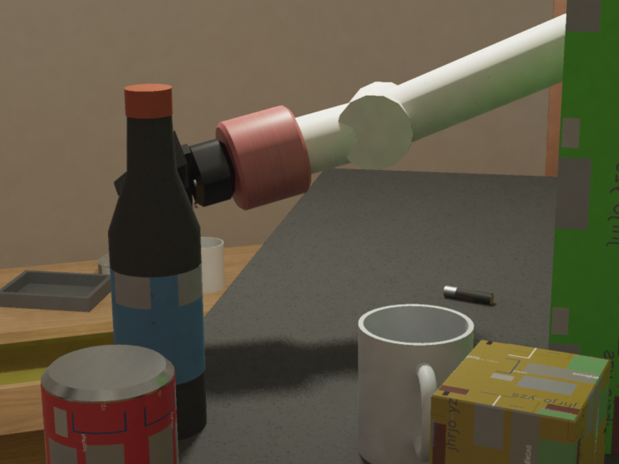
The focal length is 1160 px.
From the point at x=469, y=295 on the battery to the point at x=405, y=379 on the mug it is 33 cm.
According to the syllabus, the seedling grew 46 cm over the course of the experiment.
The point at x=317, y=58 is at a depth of 364 cm.
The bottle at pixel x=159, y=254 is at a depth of 73 cm.
